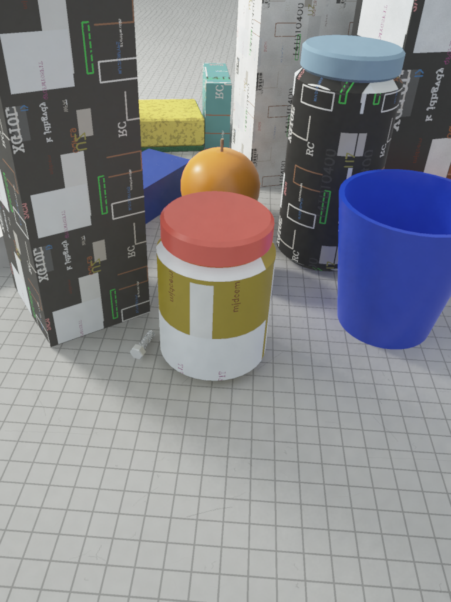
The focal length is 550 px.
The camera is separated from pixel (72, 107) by 26.6 cm.
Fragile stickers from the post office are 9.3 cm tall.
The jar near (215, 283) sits 27 cm from the camera.
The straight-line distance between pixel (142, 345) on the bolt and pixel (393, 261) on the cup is 15.4 cm.
